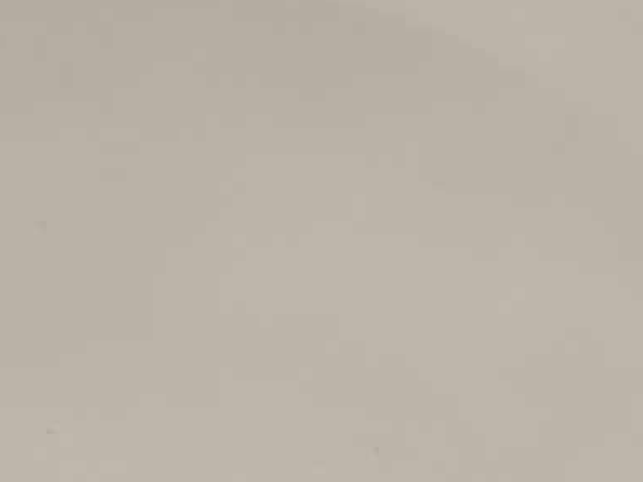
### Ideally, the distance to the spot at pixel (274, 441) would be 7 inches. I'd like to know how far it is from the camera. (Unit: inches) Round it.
9 inches

